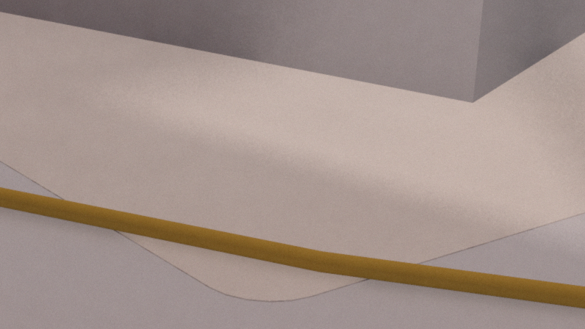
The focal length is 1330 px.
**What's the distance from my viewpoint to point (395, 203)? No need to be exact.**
Around 26 cm.

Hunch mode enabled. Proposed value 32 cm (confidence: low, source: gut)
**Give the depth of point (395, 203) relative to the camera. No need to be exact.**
Around 26 cm.

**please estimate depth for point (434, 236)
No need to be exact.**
Around 24 cm.

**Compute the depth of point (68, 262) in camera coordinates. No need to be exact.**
Around 23 cm.

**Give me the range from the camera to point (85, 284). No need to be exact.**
Around 22 cm.

